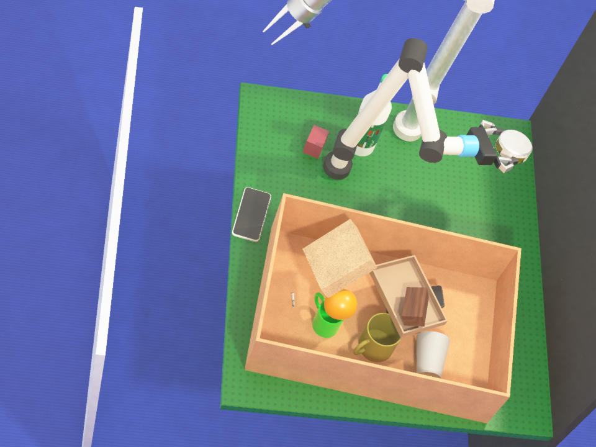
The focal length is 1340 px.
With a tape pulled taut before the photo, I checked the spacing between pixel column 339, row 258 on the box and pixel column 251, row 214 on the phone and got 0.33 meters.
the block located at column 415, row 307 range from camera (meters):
3.17
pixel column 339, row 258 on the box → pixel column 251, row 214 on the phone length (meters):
0.33
